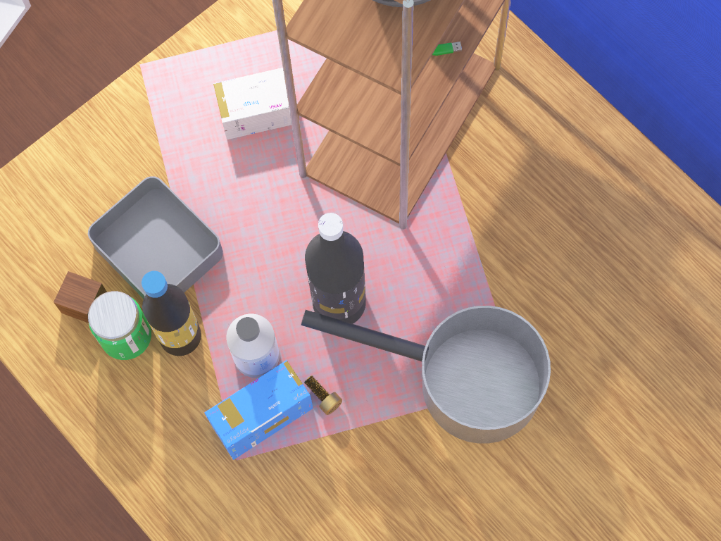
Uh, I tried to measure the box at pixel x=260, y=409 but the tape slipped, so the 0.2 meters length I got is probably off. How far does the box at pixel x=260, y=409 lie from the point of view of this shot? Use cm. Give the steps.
Physical span ≈ 13.1 cm
Edge pixels: (218, 436), (301, 383)
Span in the image = √((301 - 218)² + (436 - 383)²) = 98 px
Focal length ≈ 1370 px
Depth = focal length × physical span / span in the image = 1370 × 13.1 / 98 = 183.1 cm
